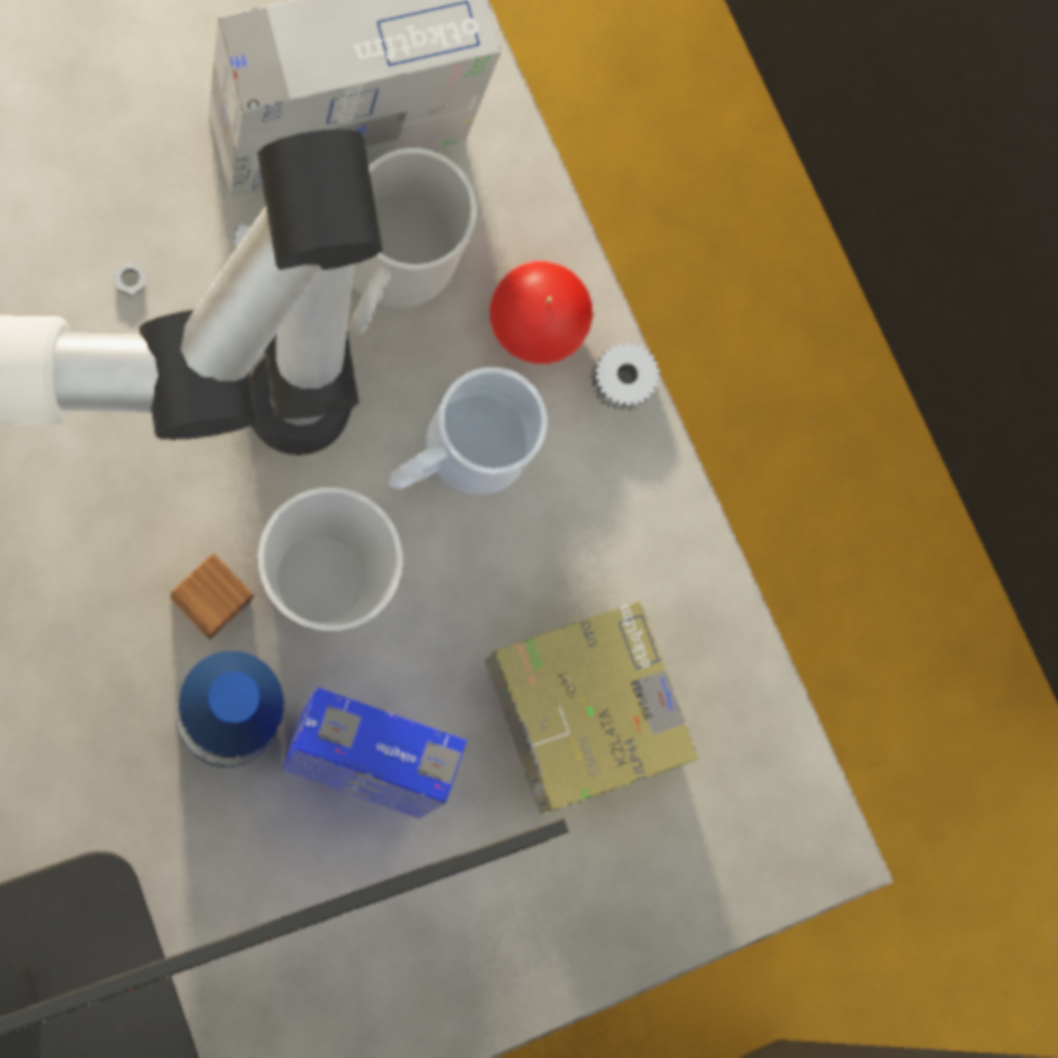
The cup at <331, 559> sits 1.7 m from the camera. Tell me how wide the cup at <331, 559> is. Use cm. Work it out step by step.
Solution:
Depth ≈ 170.0 cm (as stated)
Edges: (259, 559), (400, 559)
Apparent size = 400 - 259 = 141 px
Focal length ≈ 3140 px
Real size = depth * apparent size / focal length = 170.0 * 141 / 3140 = 7.6 cm
